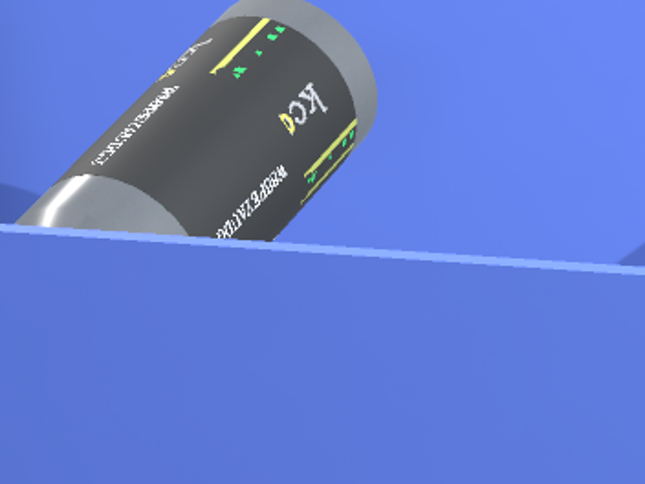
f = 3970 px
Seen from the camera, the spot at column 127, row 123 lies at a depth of 120 centimeters.
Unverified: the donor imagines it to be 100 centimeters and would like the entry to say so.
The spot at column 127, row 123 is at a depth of 120 centimeters.
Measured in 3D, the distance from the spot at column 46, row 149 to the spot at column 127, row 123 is 17.6 centimeters.
